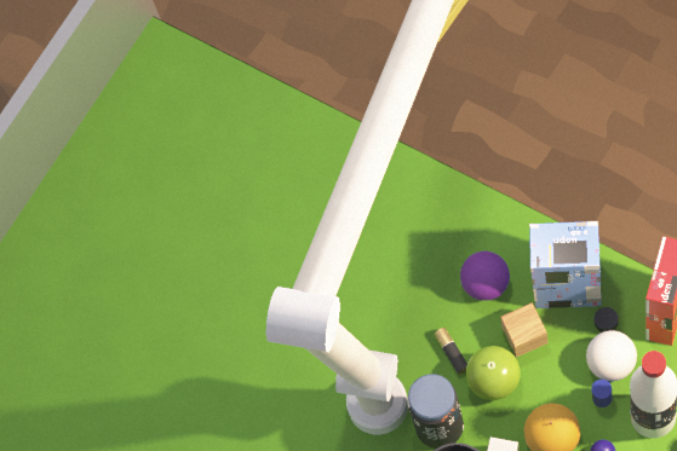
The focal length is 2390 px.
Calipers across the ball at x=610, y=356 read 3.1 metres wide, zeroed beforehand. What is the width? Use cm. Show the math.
3.1 metres can't be right, so I'll go by the picture.
Depth ~ 312.9 cm
Opposite edges: (594, 338), (628, 373)
Span in the image = sqrt((628 - 594)**2 + (373 - 338)**2) = 49 px
True span = depth * span in the image / focal length = 312.9 * 49 / 2390 = 6.4 cm
